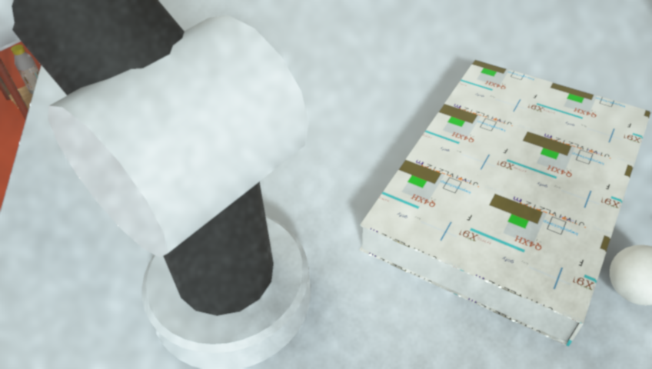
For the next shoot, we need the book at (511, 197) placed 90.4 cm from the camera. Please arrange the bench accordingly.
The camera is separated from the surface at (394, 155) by 52 cm.
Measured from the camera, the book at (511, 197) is 43.9 cm away.
